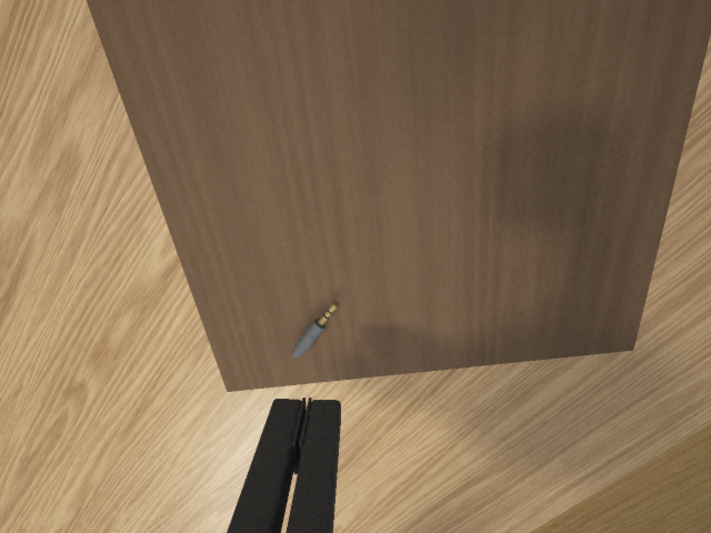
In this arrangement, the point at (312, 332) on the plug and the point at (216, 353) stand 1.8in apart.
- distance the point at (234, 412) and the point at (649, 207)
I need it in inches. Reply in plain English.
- 7.4in
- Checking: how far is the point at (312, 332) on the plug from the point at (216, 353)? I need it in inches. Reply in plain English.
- The stated value is 1.8in.
